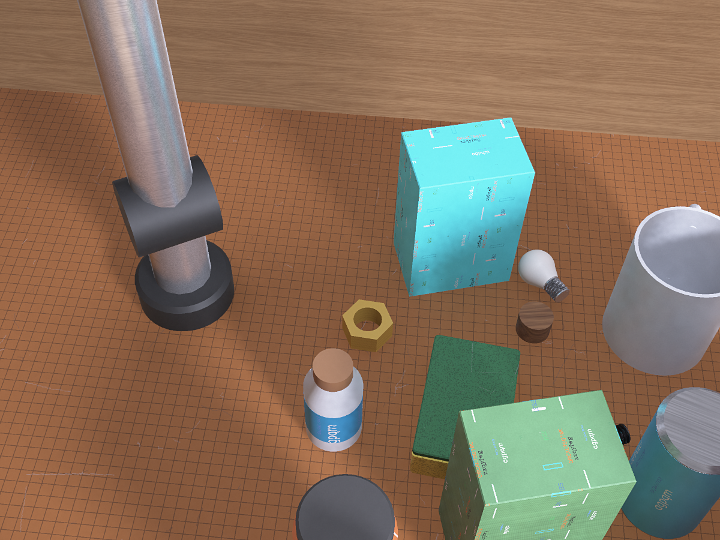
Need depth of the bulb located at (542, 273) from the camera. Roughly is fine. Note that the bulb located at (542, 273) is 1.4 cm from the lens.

It looks closer to 83 cm, so I'd double-check that 1.4 cm.

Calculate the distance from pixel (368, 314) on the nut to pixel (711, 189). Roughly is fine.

38 cm

